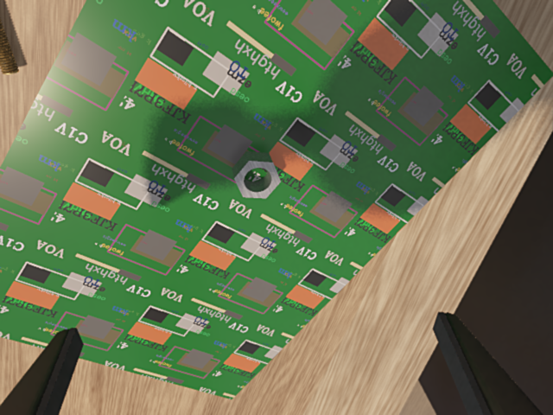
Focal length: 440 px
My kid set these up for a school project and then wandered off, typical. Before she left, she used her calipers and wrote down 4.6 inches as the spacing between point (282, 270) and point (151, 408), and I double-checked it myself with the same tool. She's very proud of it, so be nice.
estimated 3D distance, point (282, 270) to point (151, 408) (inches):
4.6
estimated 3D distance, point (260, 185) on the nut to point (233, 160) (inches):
0.4
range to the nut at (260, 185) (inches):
5
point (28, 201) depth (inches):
4.7
